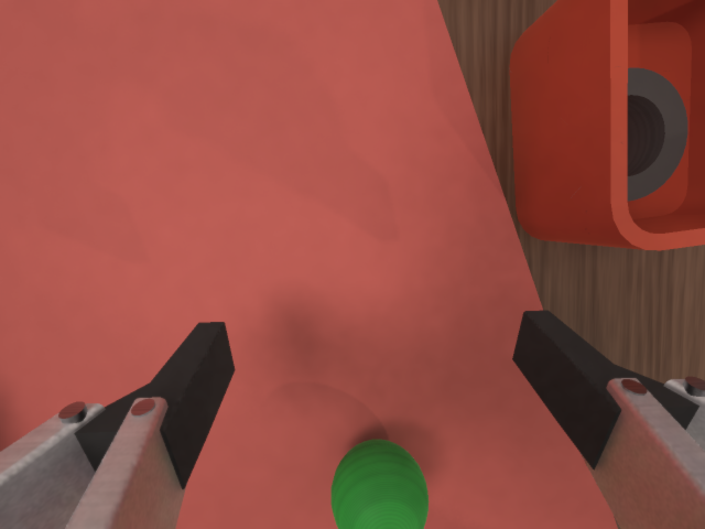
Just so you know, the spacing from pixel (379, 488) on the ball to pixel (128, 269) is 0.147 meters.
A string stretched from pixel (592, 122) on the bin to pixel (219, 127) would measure 0.146 meters.
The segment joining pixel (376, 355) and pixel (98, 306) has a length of 0.134 meters.
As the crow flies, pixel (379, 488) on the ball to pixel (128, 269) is 0.147 meters.
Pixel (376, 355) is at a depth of 0.165 meters.
